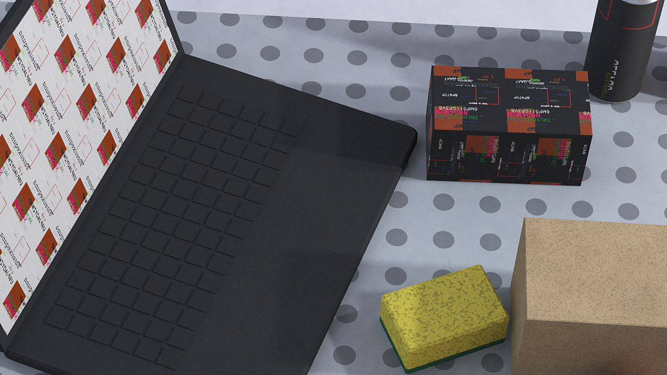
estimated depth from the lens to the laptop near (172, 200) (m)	1.47
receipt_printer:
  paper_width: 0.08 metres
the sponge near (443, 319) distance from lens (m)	1.38
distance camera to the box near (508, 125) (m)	1.46
